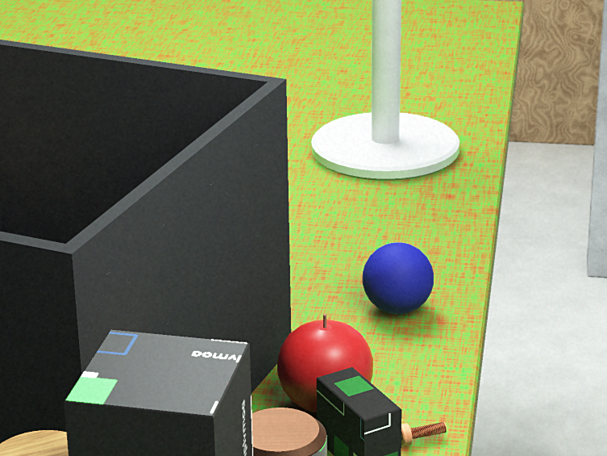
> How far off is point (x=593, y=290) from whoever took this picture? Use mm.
2831
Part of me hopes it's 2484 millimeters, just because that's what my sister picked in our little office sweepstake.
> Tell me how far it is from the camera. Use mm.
2831
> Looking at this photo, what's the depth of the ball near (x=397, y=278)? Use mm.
1287
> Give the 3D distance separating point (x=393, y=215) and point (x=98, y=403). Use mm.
715
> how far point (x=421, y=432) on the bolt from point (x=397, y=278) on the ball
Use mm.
172
